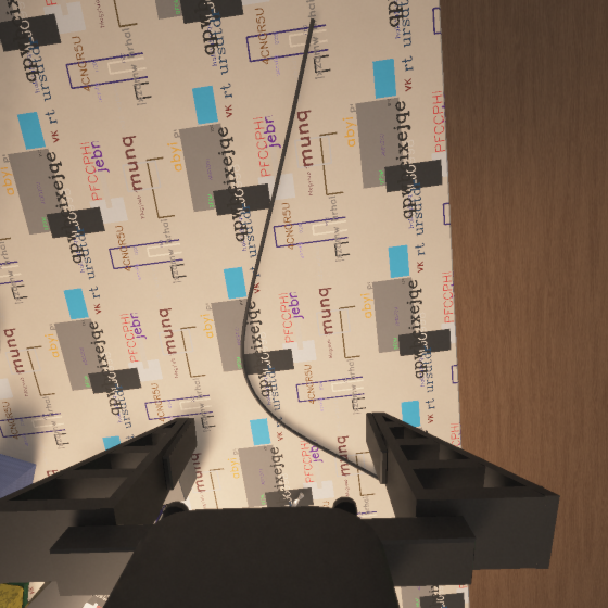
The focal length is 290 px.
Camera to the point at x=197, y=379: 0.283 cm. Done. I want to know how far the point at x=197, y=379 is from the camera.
Roughly 0.283 m. The 0.283 cm figure must have the wrong number or unit.
